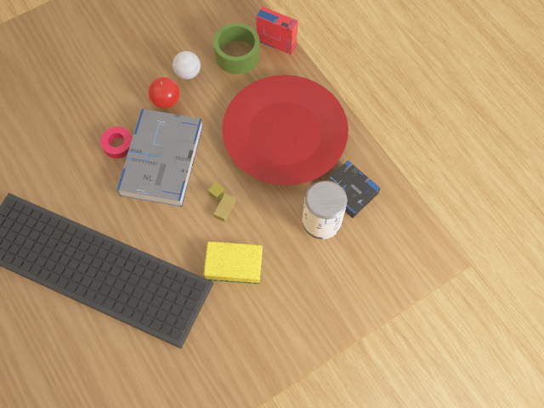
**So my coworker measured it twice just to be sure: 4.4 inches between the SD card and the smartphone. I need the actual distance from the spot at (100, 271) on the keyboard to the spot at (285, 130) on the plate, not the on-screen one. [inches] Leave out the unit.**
17.8

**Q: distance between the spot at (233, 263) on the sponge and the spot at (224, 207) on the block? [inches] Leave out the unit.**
4.6

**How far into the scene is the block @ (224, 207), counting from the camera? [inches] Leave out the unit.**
49.6

